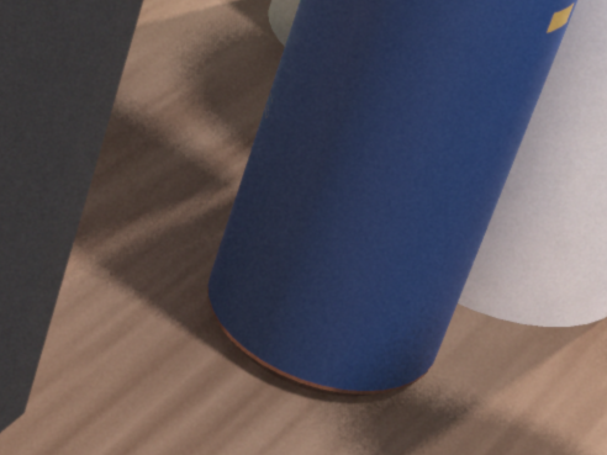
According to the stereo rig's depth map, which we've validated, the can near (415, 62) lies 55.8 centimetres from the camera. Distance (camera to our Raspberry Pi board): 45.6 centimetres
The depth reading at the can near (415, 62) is 55.8 centimetres.
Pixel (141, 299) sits 62.7 centimetres from the camera.
